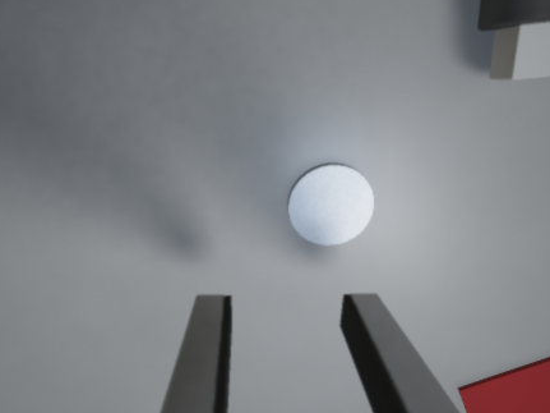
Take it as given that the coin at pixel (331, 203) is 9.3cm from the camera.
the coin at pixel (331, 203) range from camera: 9.3cm
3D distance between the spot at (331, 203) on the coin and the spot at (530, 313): 7.4cm
